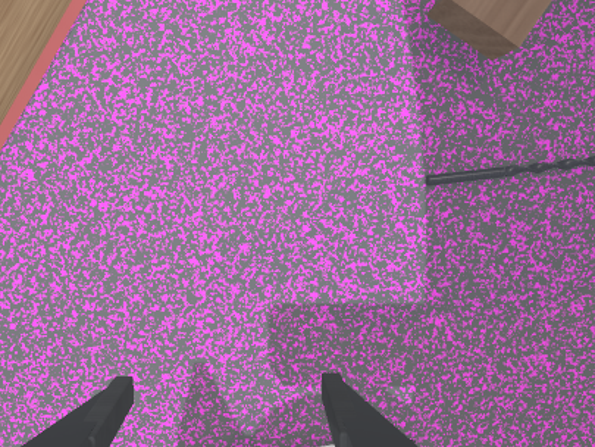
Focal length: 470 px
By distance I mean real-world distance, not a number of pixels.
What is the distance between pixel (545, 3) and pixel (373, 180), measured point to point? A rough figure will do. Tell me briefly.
The 3D distance between pixel (545, 3) and pixel (373, 180) comes to 9 cm.
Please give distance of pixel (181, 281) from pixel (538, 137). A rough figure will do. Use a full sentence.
The vector from pixel (181, 281) to pixel (538, 137) has a length of 16 cm.
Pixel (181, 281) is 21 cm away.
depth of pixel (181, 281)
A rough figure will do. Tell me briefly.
The camera is separated from pixel (181, 281) by 21 cm.
